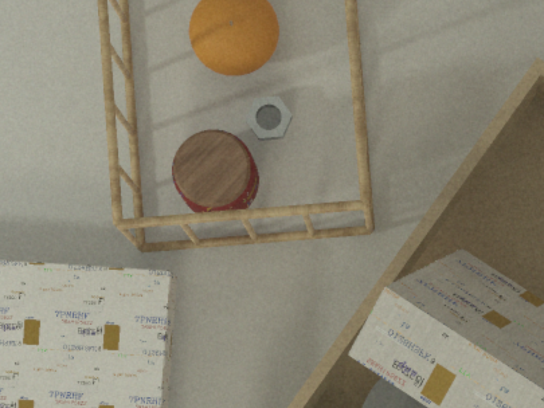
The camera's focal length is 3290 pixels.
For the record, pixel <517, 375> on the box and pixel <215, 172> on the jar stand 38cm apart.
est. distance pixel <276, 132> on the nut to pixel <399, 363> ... 36cm
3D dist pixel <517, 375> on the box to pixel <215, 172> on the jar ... 38cm
